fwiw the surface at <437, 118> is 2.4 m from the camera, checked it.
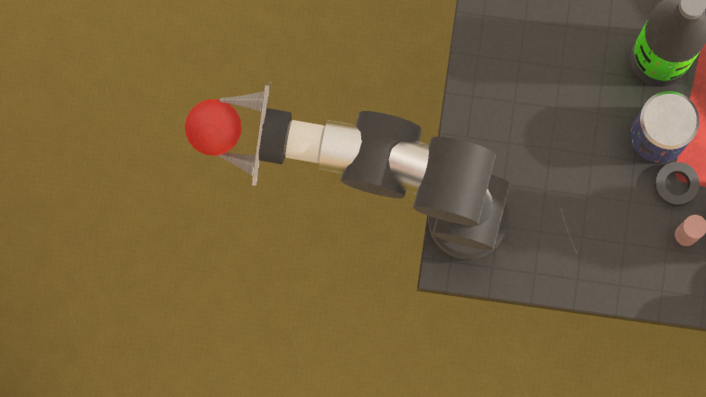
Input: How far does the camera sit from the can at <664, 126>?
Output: 1.87 m
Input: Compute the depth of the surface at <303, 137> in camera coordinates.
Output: 1.76 m
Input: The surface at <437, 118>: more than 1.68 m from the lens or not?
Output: yes
